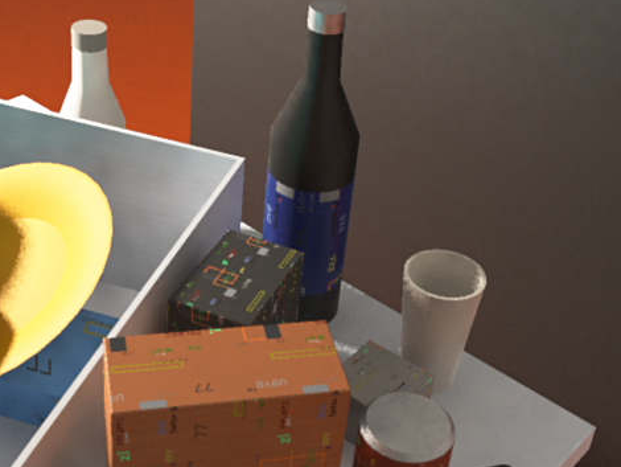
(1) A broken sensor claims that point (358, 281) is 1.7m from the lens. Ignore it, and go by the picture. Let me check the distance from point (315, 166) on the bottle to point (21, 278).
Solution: 0.25m
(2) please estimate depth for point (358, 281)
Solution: 1.49m
